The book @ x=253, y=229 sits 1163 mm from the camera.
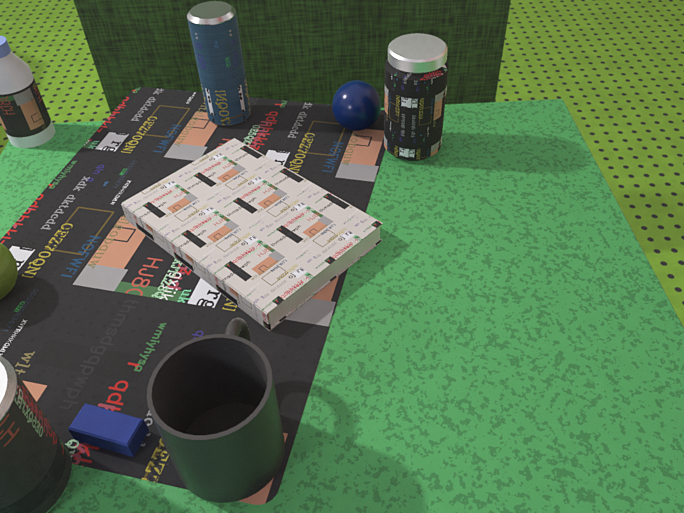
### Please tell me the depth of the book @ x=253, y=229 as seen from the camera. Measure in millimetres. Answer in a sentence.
In camera coordinates, the book @ x=253, y=229 has a depth of 1163 mm.

